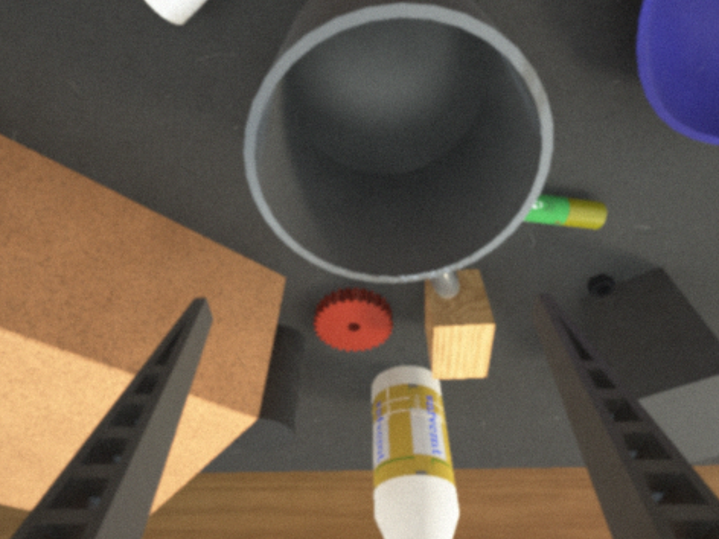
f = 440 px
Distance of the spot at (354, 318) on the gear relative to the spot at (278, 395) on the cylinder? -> About 6.3 centimetres
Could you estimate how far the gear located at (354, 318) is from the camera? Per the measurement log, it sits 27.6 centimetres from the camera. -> 27.6 centimetres
